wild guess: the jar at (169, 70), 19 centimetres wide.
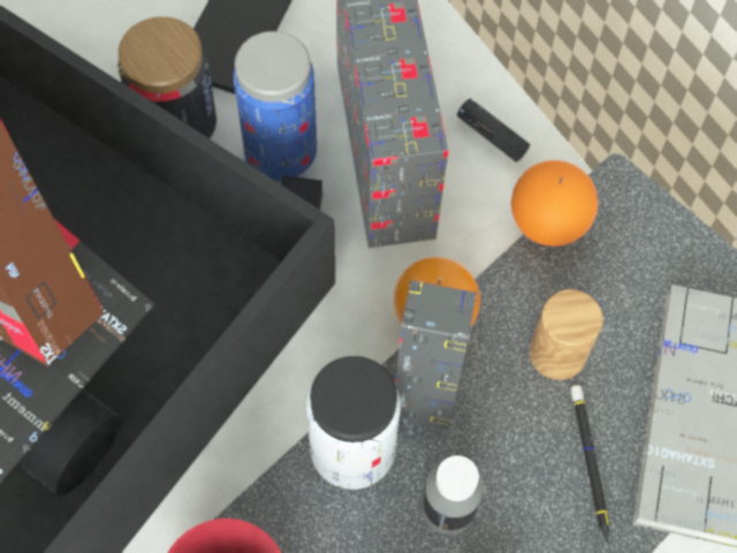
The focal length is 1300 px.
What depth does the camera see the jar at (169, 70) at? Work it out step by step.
Real span ≈ 8.8 cm
Edges: (124, 33), (212, 90)
Apparent span = √((212 - 124)² + (90 - 33)²) = 105 px
Distance from the camera = focal length × real span / apparent span = 1300 × 8.8 / 105 = 109.0 cm
